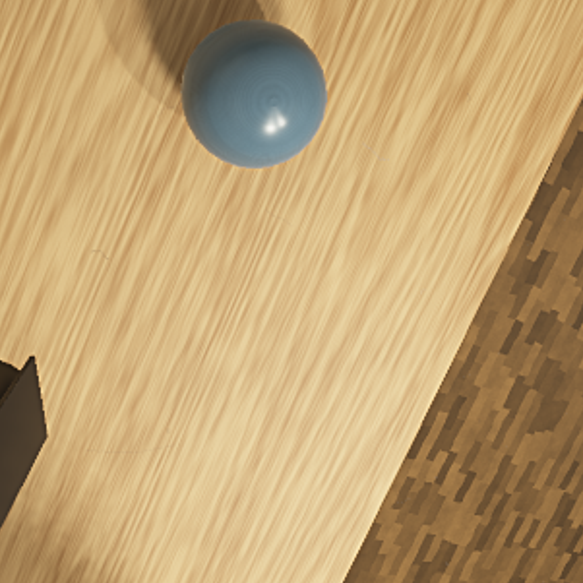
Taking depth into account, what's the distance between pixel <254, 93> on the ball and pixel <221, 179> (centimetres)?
8.2 centimeters
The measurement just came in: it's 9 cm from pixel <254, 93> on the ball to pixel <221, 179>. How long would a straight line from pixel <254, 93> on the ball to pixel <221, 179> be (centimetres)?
9 centimeters
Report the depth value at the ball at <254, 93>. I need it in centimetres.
32.6 centimeters
